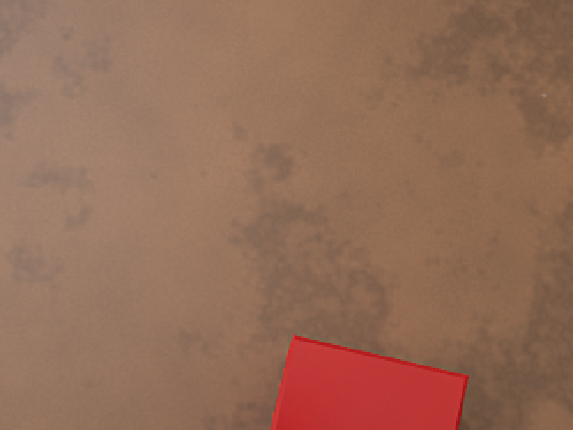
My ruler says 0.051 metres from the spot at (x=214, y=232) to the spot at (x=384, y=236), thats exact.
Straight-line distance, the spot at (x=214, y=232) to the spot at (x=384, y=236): 0.051 metres.
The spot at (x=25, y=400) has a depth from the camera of 0.241 metres.
